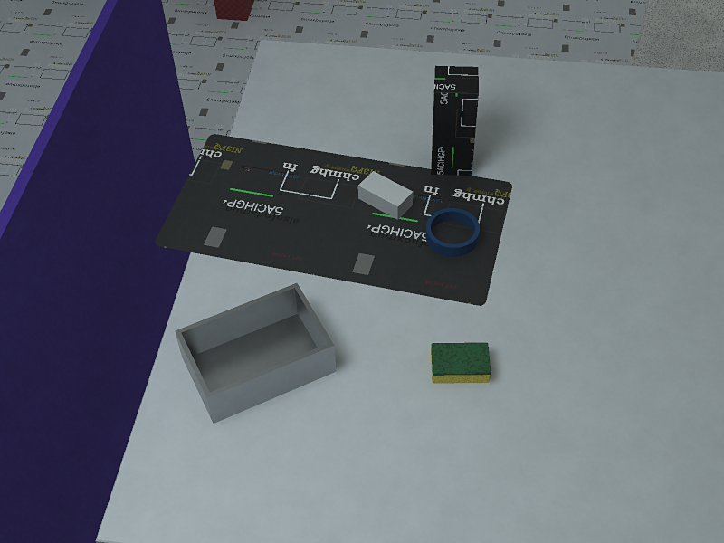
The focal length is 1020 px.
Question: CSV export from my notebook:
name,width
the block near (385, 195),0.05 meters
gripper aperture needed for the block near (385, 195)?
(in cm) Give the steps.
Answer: Physical span ≈ 5.0 cm (given)
Answer: 5.0 cm
